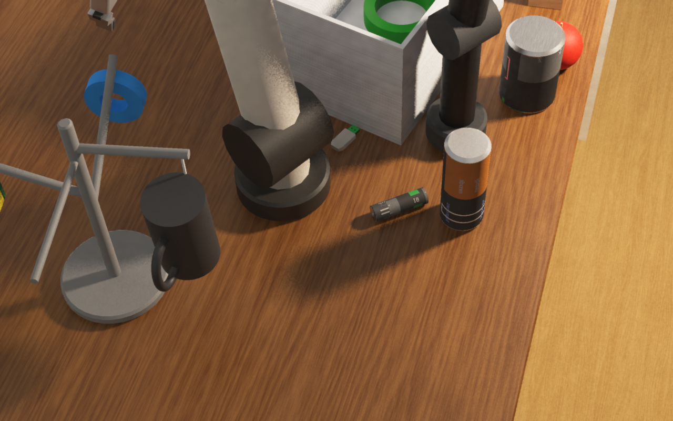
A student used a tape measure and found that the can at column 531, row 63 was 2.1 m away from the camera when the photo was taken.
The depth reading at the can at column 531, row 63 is 2.1 m.
